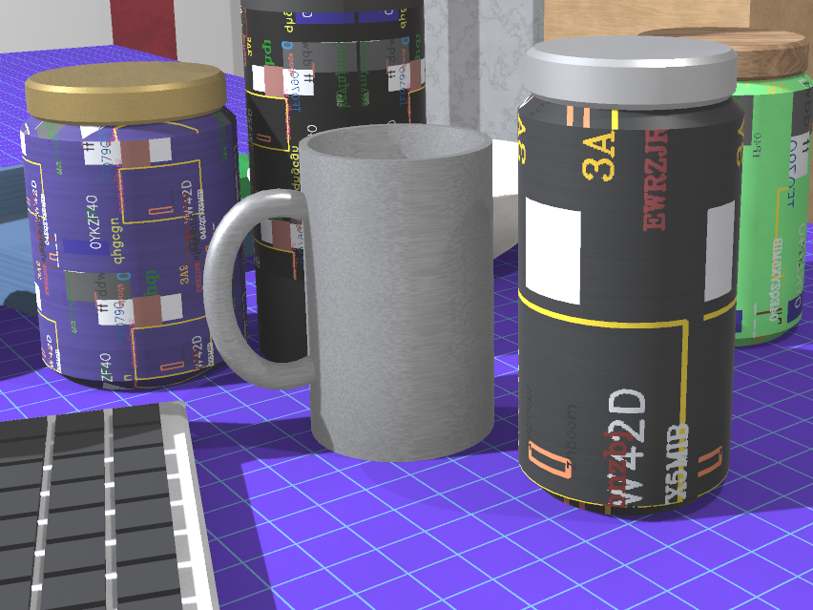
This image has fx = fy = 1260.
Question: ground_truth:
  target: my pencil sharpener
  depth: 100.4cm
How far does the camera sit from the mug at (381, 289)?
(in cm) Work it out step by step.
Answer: Physical size ≈ 10.1 cm
Endpoints: (203, 293), (492, 292)
Apparent size = √((492 - 203)² + (293 - 292)²) = 289 px
Distance from the camera = focal length · physical size / apparent size = 1260 · 10.1 / 289 = 44.0 cm
